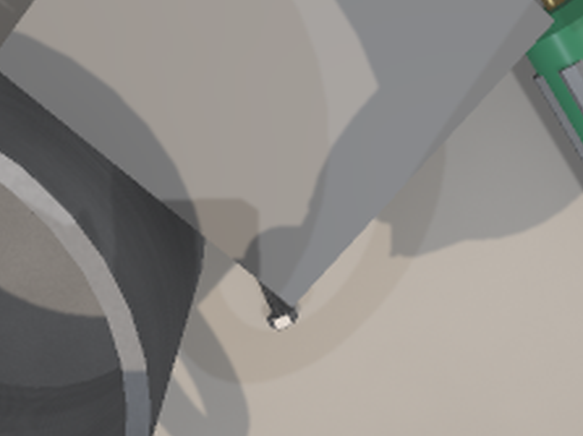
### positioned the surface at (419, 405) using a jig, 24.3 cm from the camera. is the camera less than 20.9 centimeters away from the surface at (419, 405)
No.

